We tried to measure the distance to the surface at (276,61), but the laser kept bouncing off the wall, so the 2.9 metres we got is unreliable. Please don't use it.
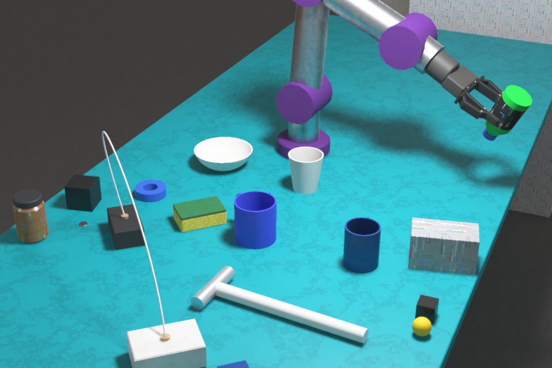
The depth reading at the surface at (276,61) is 2.6 metres.
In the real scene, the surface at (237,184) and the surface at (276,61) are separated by 0.8 metres, point to point.
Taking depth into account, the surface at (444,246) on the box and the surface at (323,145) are 0.5 metres apart.
